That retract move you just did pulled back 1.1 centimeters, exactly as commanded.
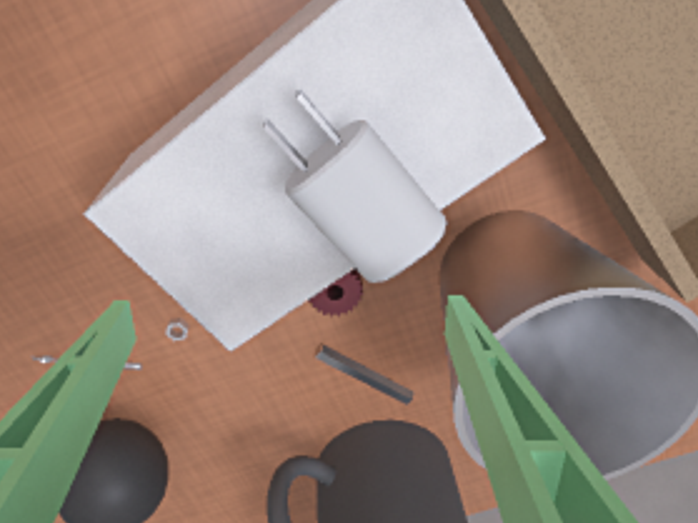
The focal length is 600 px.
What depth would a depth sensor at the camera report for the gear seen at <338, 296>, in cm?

The gear seen at <338, 296> sits about 26.2 centimeters away.

